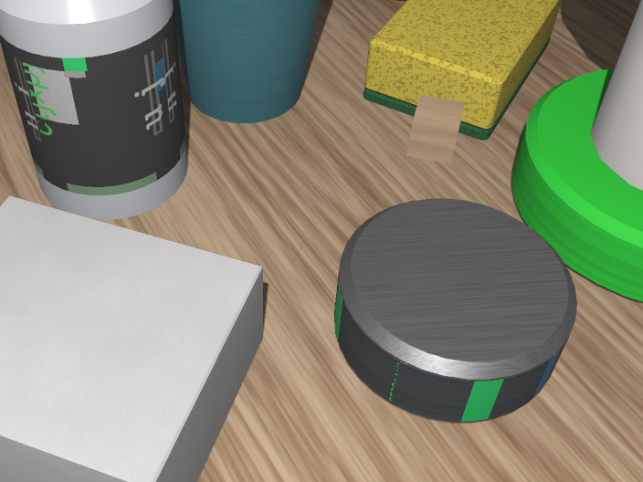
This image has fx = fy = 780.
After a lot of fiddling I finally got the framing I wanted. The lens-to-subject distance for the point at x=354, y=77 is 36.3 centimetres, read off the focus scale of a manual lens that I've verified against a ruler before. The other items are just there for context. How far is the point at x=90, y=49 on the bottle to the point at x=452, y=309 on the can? 13.6 centimetres
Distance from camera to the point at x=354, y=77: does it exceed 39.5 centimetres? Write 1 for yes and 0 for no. 0
